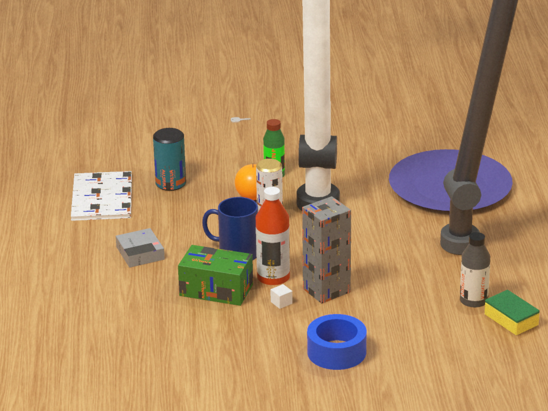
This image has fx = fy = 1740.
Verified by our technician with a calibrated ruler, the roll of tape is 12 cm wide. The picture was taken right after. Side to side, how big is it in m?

0.12m

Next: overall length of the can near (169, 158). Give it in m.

about 0.15m

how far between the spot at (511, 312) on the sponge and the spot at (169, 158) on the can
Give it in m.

about 0.95m

